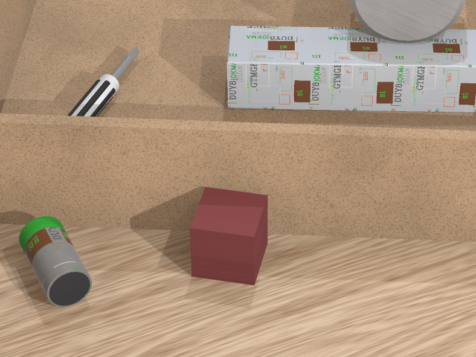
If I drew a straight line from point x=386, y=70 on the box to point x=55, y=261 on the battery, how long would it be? 25.4 centimetres
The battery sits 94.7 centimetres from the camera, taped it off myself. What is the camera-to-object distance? 94.7 centimetres
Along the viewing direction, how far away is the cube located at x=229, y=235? 95.3 centimetres
